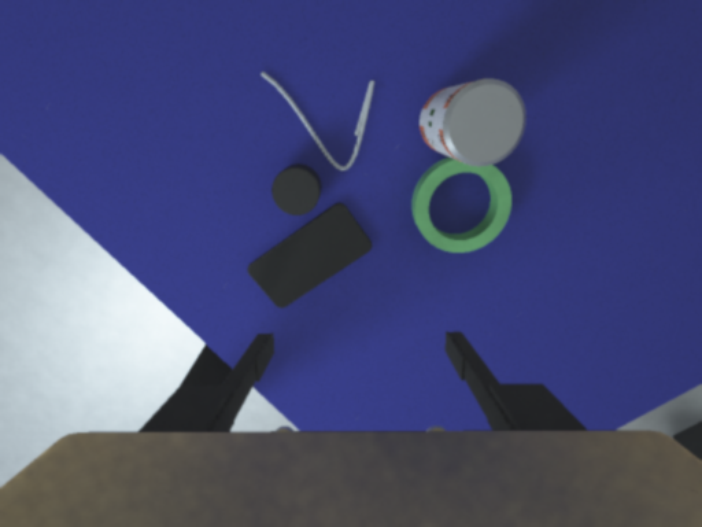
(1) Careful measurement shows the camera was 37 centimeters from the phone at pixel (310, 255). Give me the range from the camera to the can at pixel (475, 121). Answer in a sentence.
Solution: Seen from the camera, the can at pixel (475, 121) lies at a depth of 24.5 centimeters.
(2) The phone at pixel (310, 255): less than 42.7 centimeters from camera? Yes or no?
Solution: Yes.
